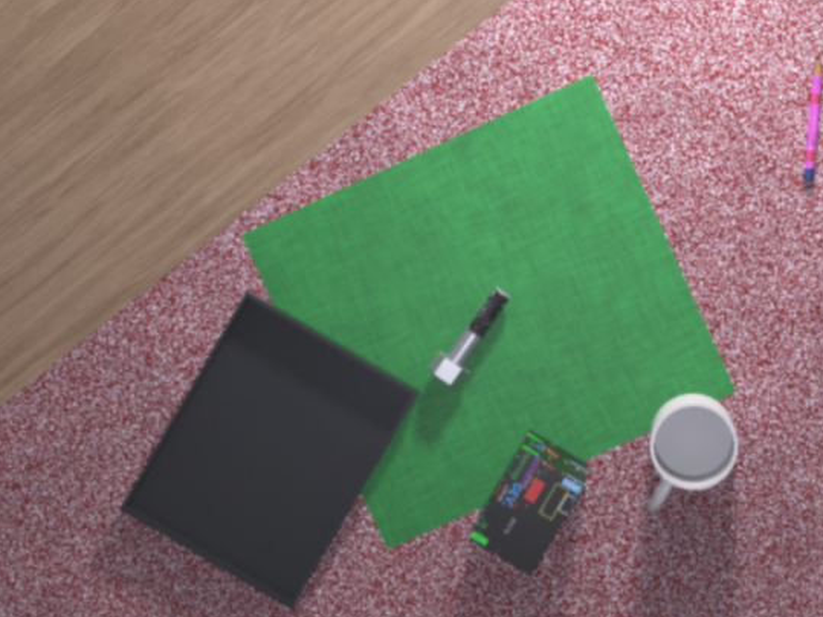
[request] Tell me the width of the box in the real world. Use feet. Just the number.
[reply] 0.2
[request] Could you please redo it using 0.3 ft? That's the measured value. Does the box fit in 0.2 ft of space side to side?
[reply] nope
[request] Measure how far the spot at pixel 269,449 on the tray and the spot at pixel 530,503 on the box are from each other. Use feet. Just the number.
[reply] 1.4
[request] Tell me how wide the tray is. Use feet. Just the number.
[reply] 0.8
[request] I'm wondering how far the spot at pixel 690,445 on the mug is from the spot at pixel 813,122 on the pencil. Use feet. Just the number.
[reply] 1.5
